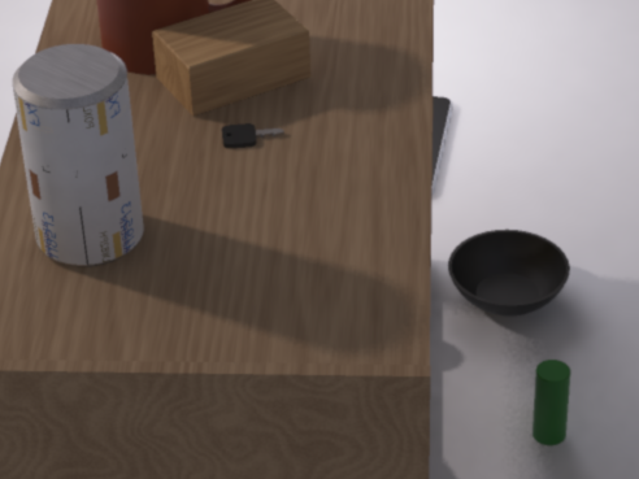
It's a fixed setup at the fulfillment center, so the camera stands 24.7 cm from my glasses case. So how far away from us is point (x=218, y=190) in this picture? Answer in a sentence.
In camera coordinates, point (x=218, y=190) has a depth of 120.3 cm.

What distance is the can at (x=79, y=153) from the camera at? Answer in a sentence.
The can at (x=79, y=153) is at a depth of 108.9 cm.

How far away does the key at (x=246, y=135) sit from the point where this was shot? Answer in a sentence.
Measured from the camera, the key at (x=246, y=135) is 124.4 cm away.

